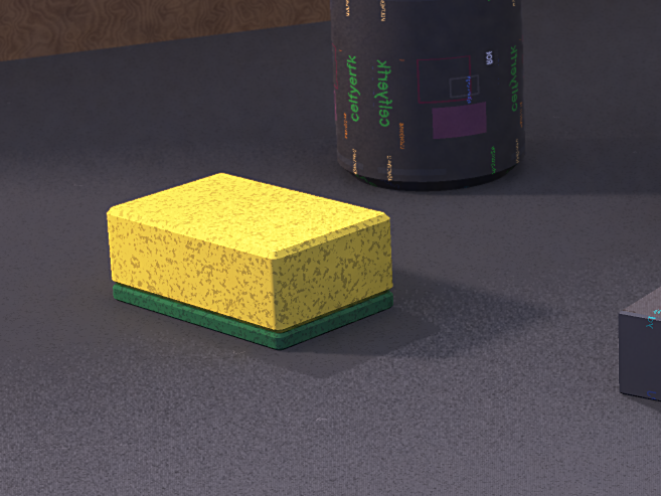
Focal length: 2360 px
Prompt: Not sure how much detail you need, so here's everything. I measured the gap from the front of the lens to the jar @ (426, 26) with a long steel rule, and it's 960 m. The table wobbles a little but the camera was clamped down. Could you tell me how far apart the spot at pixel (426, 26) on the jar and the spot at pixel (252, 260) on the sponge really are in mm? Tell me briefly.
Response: Estimated: 188mm.

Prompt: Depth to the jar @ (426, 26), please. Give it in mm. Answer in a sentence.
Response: I think there's been a mix-up: it looks like 960mm, not 960 m.

